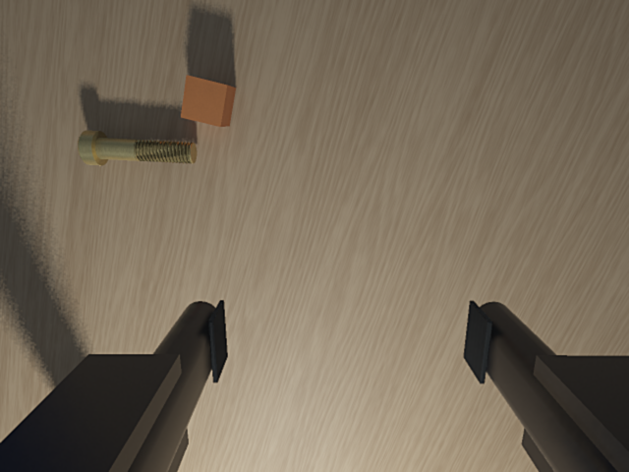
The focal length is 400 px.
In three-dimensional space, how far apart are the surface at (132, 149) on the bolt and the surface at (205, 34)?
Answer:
That's roughly 3.8 inches.
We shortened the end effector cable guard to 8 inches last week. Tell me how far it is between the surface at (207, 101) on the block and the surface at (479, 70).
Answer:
The distance is about 7.5 inches.
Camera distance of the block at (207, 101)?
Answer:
10.4 inches from the camera.
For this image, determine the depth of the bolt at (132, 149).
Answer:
Close to 11.1 inches.
